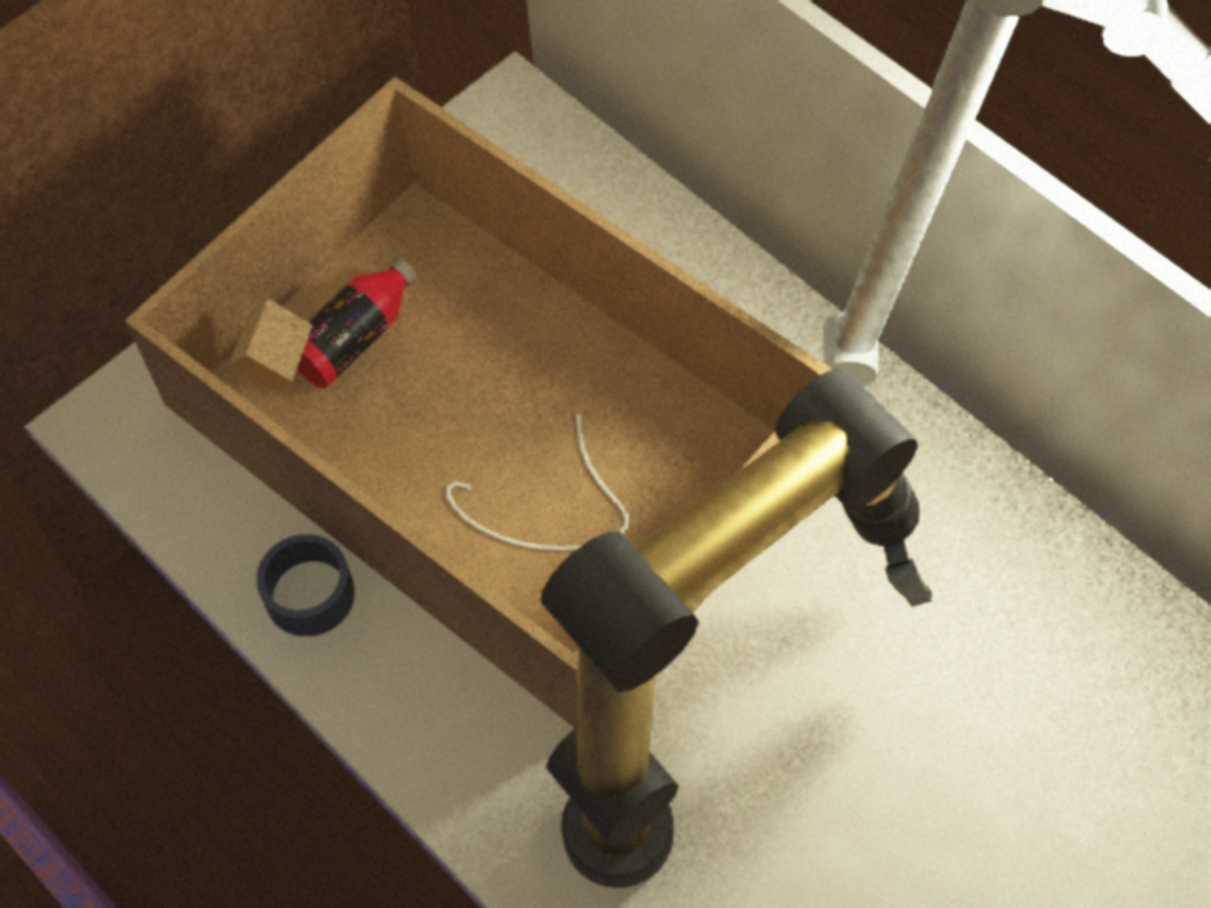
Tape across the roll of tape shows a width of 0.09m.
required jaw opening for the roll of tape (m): 0.09
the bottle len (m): 0.17
